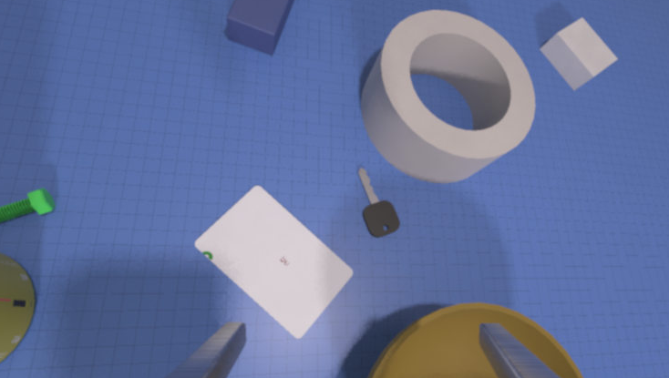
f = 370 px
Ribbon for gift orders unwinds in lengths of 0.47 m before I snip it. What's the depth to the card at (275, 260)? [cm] 23.4
